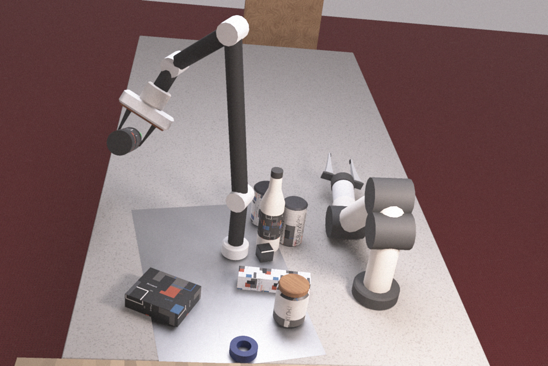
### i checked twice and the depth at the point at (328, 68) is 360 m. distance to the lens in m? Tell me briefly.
That 360 m doesn't fit this picture. I'd estimate 2.95 m.

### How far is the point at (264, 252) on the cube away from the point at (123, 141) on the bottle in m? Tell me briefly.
roughly 0.44 m

